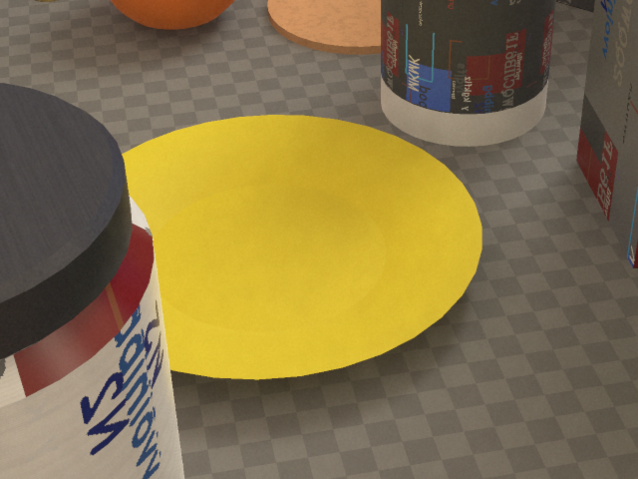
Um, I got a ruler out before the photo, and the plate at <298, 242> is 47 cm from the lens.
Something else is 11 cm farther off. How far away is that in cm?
58 cm.
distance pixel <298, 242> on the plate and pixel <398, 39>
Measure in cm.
10.1 cm.
